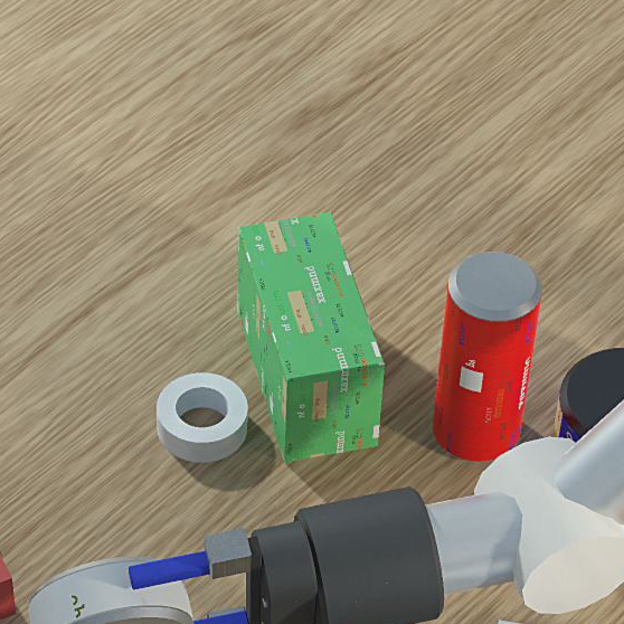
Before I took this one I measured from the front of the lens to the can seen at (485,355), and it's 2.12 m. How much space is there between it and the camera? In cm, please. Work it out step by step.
Distance from the camera = 212.0 cm (from the question)
There's nothing to calculate: the depth is 212.0 cm.
